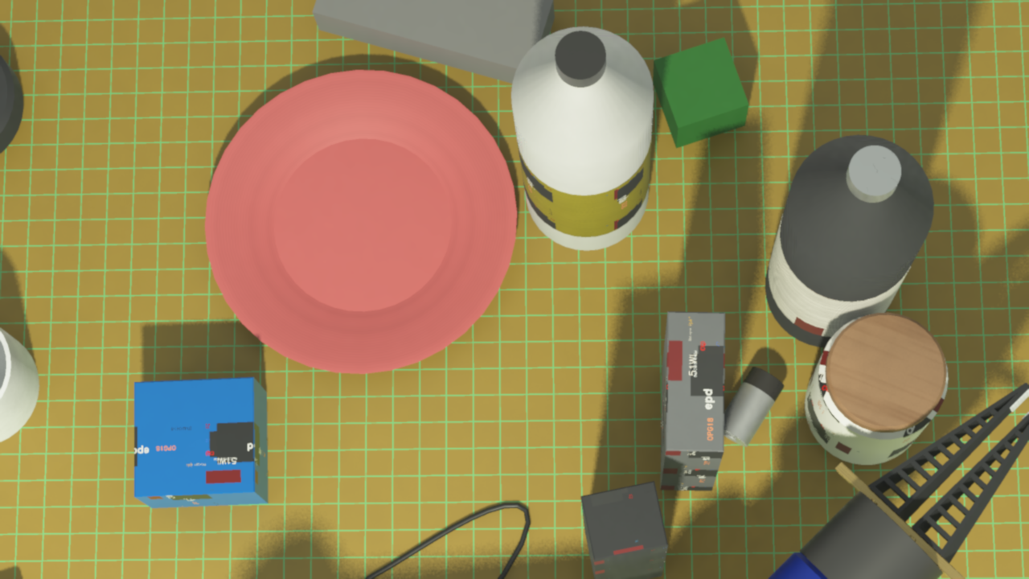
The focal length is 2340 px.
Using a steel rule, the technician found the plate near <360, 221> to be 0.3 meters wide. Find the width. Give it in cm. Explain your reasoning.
Actual size: about 30.0 cm (from the question)
So the width is 30.0 cm.
